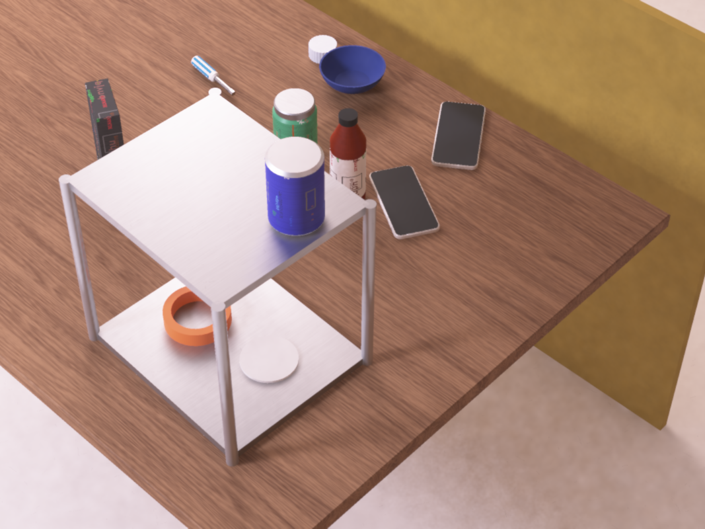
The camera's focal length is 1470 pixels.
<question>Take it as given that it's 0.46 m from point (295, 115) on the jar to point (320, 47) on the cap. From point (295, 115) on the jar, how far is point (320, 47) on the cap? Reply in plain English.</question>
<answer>I'll go with the given 0.46 m.</answer>
